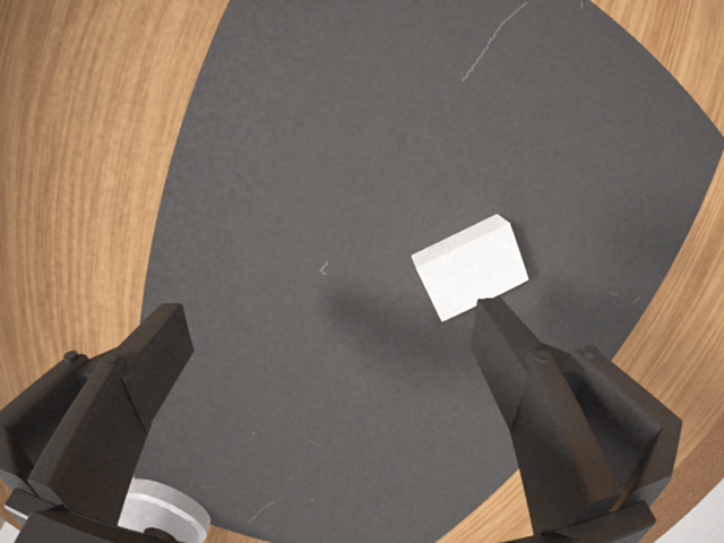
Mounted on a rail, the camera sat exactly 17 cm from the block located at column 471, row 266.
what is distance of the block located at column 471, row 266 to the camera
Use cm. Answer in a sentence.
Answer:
That's 17 cm.
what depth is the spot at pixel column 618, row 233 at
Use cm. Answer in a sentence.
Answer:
That's 18.1 cm.
